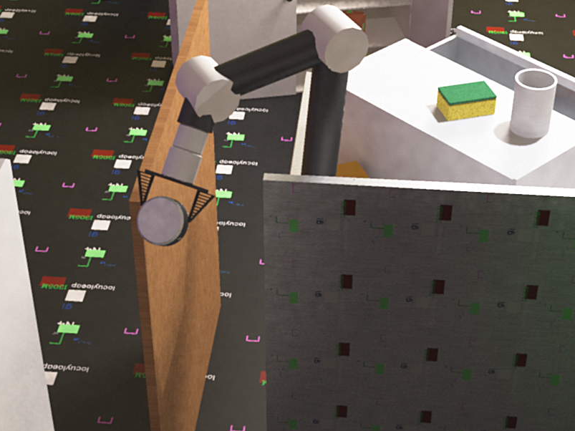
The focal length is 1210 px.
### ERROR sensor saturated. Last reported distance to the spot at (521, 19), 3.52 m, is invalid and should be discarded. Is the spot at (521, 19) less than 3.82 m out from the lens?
no

